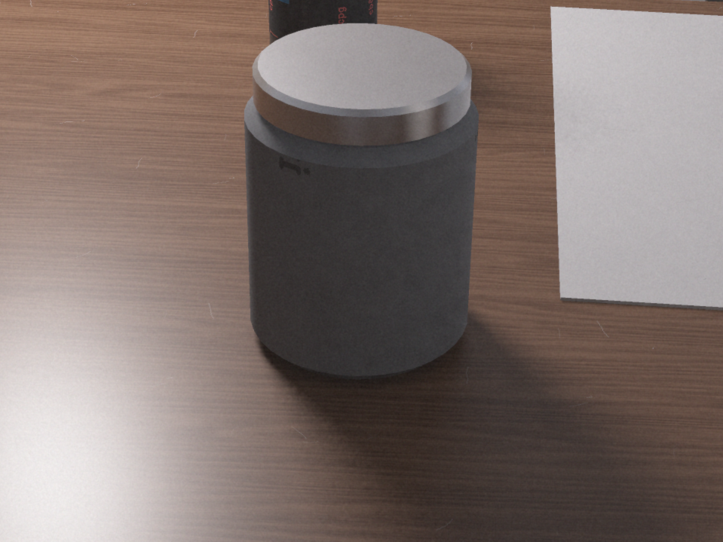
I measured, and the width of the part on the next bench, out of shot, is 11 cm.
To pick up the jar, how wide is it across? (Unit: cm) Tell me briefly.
Something like 8.4 cm.

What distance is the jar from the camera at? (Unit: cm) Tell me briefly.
It's 51 cm away.

